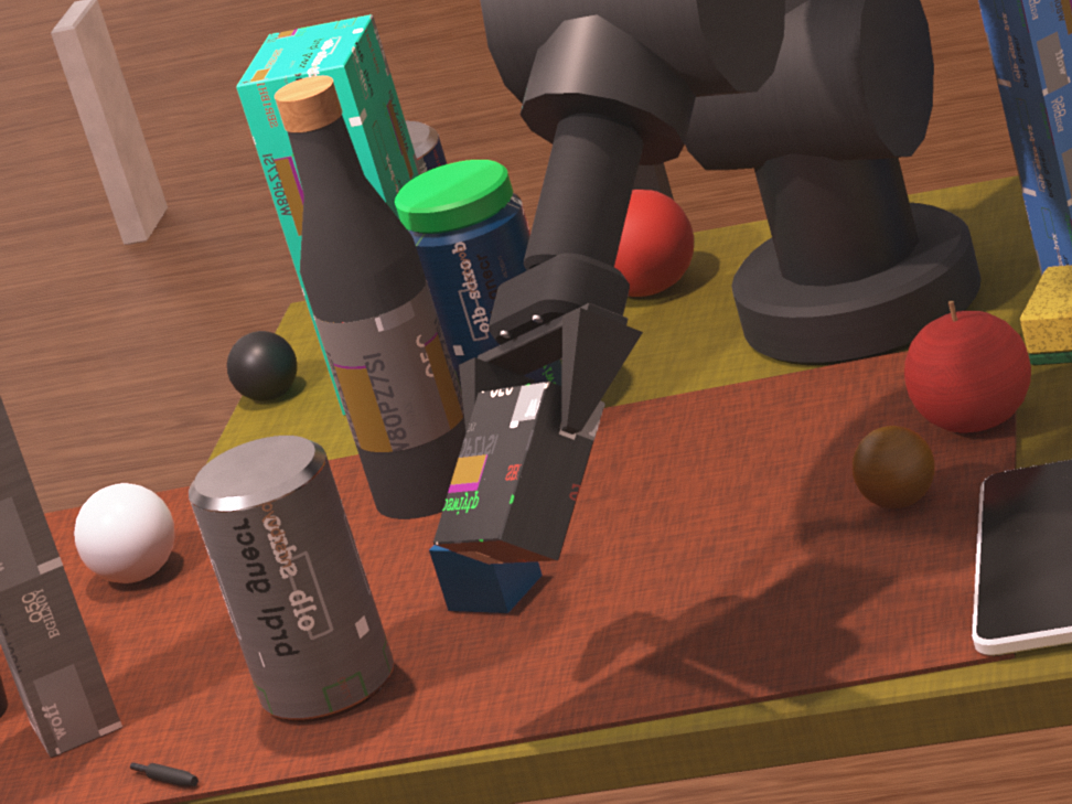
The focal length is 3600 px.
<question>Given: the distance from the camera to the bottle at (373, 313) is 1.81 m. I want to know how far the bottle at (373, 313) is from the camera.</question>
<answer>1.81 m.</answer>
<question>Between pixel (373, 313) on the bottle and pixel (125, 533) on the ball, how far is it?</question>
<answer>0.17 m.</answer>
